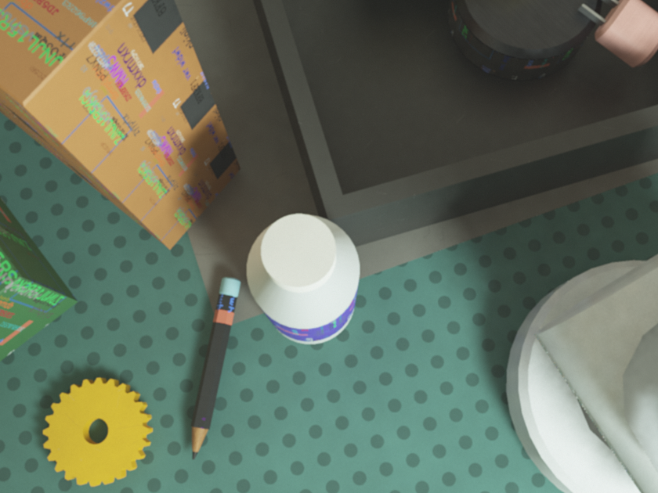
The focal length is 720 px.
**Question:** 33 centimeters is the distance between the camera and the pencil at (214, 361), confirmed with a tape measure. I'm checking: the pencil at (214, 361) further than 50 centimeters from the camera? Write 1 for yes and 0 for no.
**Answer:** 0

